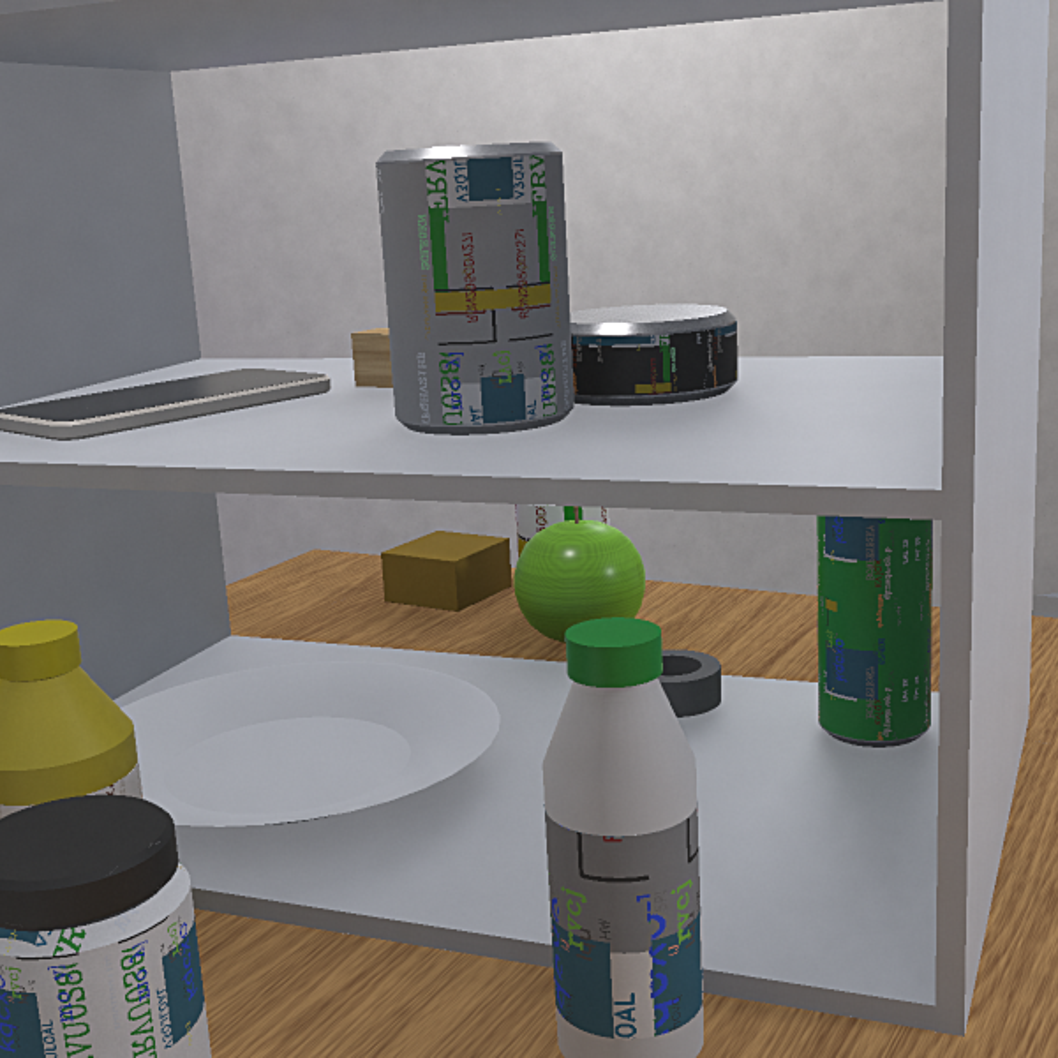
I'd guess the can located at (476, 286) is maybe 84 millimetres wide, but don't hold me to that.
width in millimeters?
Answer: 71 millimetres
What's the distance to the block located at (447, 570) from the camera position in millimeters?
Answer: 976 millimetres
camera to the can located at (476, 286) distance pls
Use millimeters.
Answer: 562 millimetres
